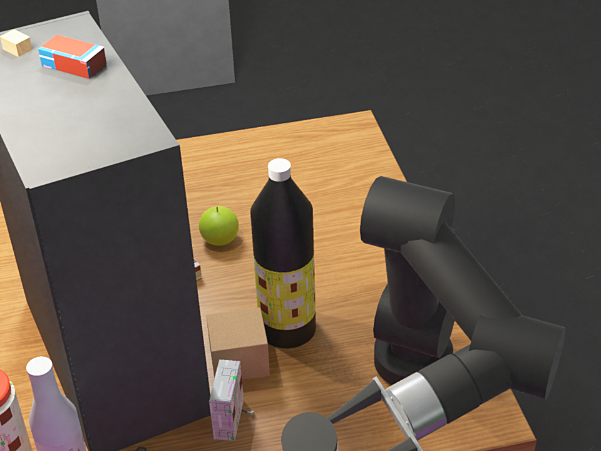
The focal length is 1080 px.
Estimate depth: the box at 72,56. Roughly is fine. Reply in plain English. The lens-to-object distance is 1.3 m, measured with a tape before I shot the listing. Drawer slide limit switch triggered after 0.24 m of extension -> The camera is separated from the box at 72,56 by 1.3 m.
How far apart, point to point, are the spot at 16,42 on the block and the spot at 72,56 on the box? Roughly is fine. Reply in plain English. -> The spot at 16,42 on the block and the spot at 72,56 on the box are 0.1 m apart.
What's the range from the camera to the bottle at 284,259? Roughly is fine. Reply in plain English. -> The depth of the bottle at 284,259 is 1.5 m.
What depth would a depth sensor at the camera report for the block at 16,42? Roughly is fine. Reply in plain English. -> In camera coordinates, the block at 16,42 has a depth of 1.3 m.
